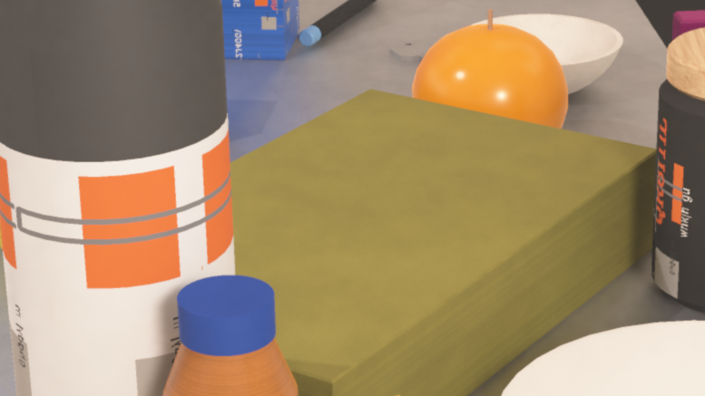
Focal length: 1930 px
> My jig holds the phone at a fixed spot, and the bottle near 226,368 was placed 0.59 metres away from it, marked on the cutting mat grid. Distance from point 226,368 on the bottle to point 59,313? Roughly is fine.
I get 0.06 metres.
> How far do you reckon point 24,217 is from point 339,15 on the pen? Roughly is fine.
0.6 metres
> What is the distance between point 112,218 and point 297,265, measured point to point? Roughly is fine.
0.17 metres
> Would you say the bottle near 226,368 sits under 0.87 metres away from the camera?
yes
